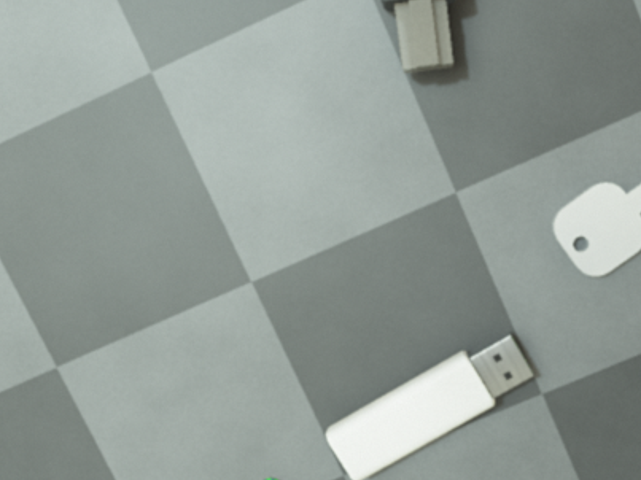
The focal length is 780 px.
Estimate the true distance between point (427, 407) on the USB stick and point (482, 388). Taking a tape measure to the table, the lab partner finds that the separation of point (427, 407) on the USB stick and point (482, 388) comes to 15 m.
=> I think there's been a mix-up: it looks like 15 mm, not 15 m.
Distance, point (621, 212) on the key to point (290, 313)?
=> Roughly 86 mm.
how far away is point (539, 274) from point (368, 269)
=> It's about 43 mm.
